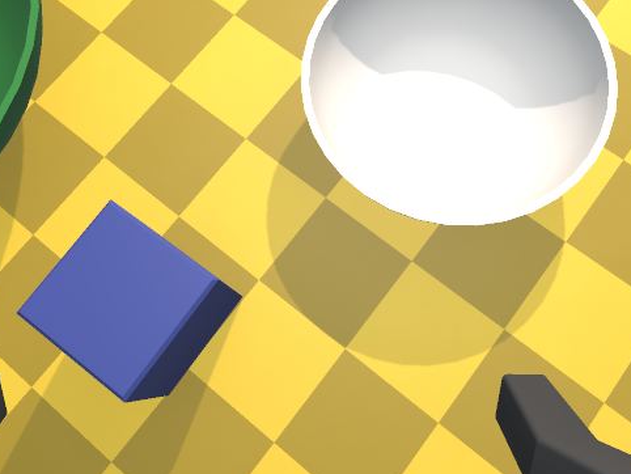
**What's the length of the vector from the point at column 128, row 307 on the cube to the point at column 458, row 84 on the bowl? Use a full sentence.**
The distance from the point at column 128, row 307 on the cube to the point at column 458, row 84 on the bowl is 16 cm.

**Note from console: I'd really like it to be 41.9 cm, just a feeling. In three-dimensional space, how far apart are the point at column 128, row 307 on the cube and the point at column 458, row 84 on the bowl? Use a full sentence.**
The segment joining the point at column 128, row 307 on the cube and the point at column 458, row 84 on the bowl has a length of 16 cm.

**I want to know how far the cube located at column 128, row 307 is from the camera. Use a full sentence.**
Measured from the camera, the cube located at column 128, row 307 is 17.4 cm away.

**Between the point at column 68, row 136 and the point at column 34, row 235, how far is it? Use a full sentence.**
The straight-line distance between the point at column 34, row 235 and the point at column 68, row 136 is 4.5 cm.

